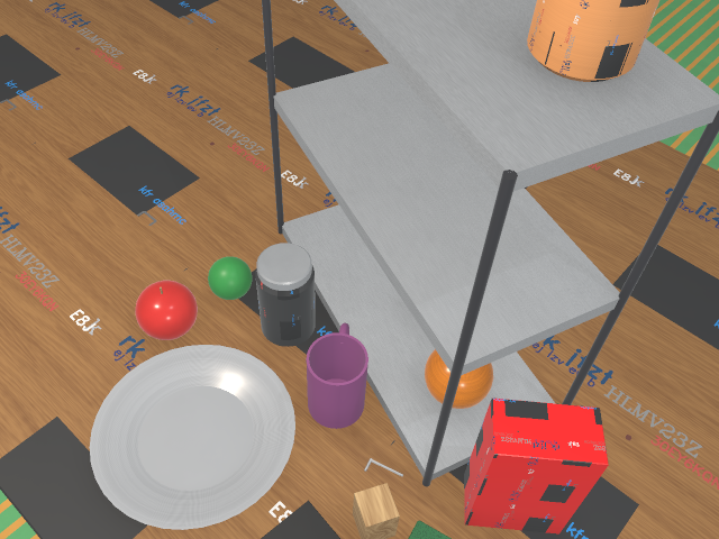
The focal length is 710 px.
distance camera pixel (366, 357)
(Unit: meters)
0.775 meters.
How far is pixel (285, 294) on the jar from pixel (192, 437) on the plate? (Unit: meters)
0.193 meters.
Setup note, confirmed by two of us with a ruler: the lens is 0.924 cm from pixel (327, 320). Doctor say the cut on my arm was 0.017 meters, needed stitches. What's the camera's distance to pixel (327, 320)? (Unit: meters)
0.924 cm can't be right. It looks like about 0.924 meters.
